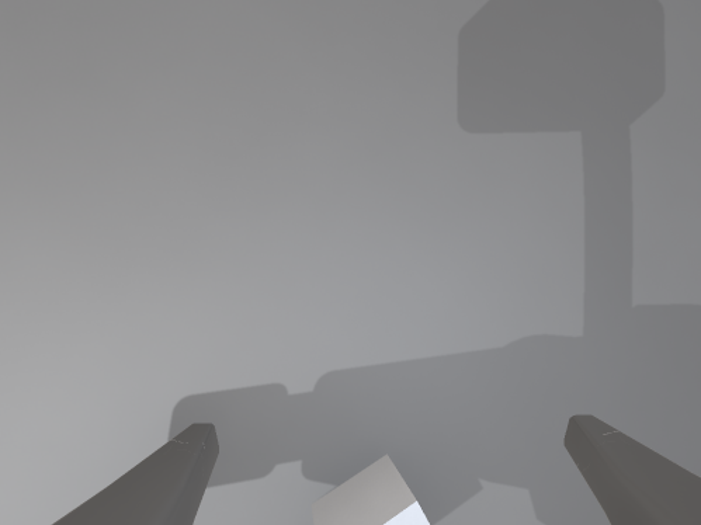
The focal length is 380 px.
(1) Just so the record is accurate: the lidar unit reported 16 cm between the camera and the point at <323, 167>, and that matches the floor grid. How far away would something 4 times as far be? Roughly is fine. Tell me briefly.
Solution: It works out to 64 cm.
